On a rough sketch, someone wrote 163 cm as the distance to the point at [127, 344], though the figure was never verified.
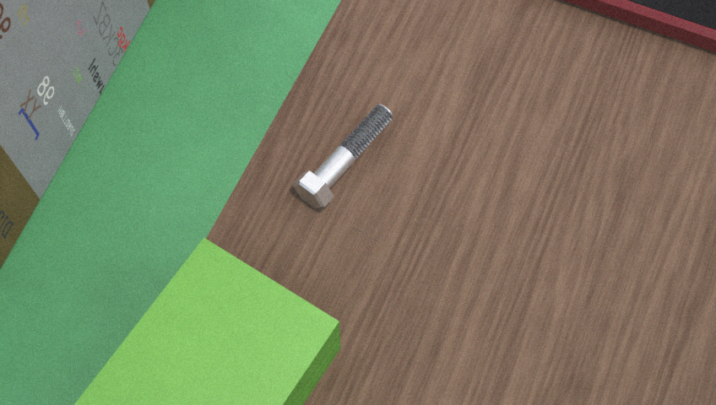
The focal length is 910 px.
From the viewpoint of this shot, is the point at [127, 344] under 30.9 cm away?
Yes.

